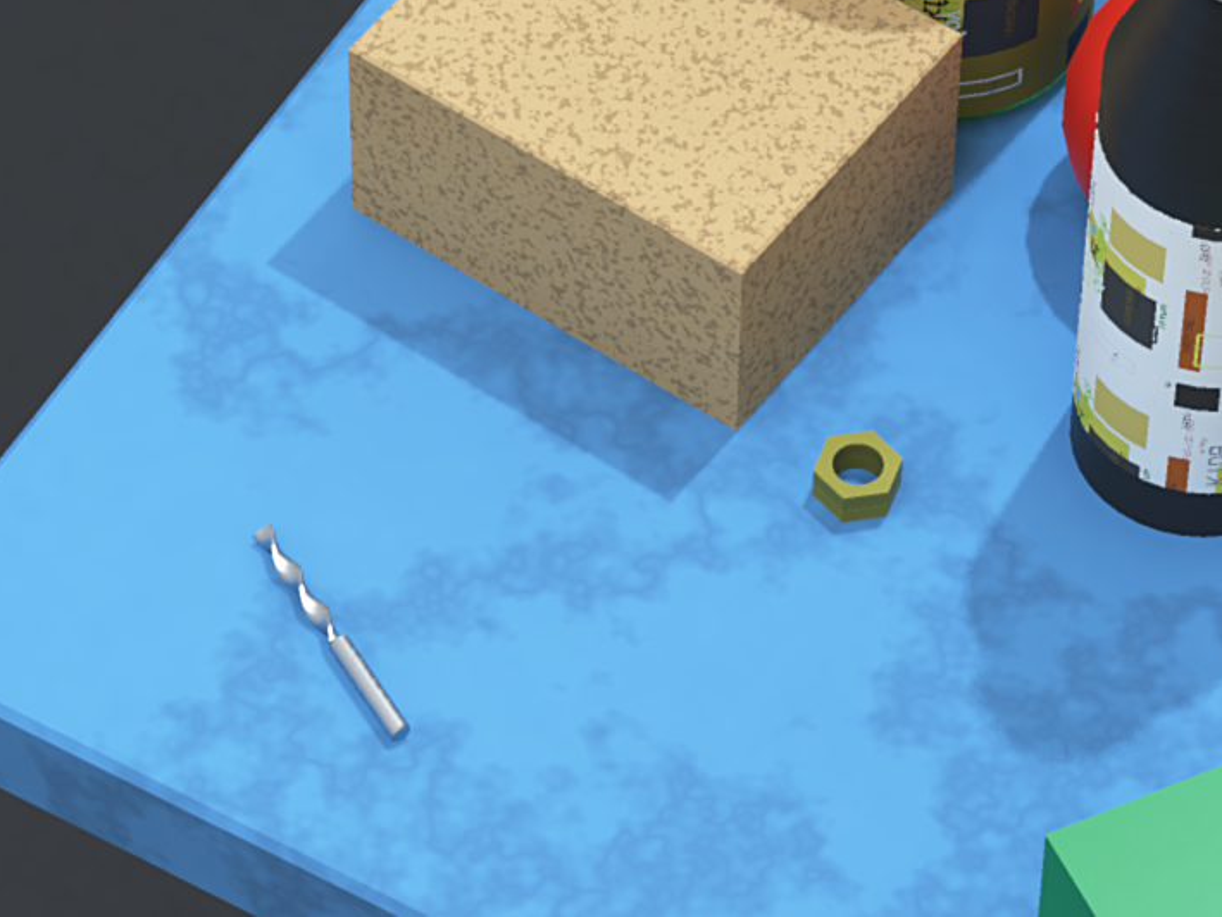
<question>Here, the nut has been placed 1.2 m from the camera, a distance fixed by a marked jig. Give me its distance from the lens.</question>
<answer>1.2 m</answer>
